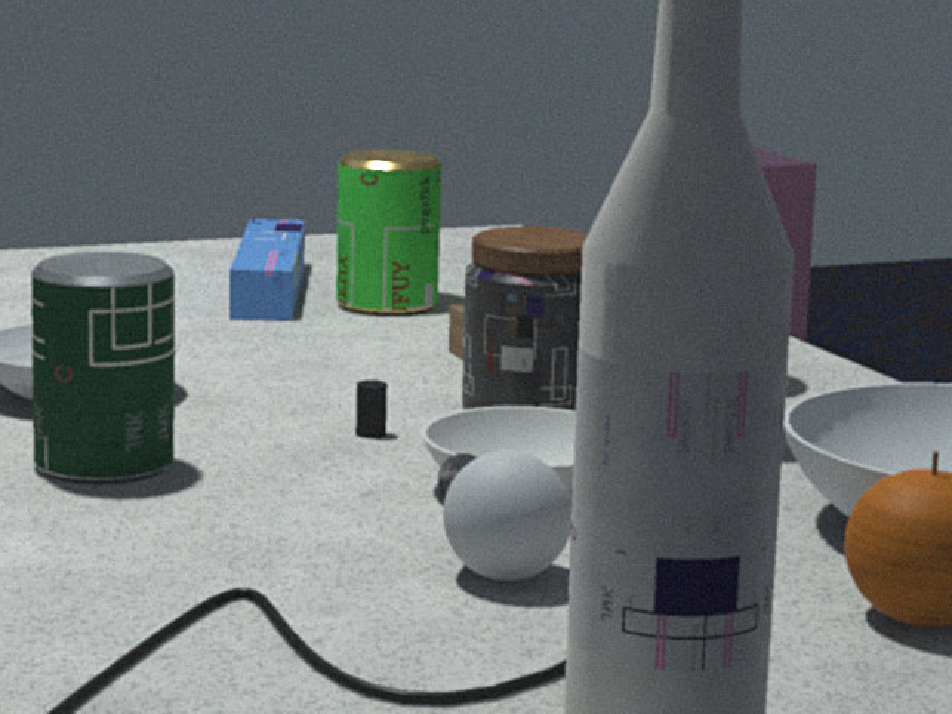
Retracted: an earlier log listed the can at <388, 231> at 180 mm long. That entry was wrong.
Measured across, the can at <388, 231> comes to 72 mm.
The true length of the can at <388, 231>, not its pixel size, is 117 mm.
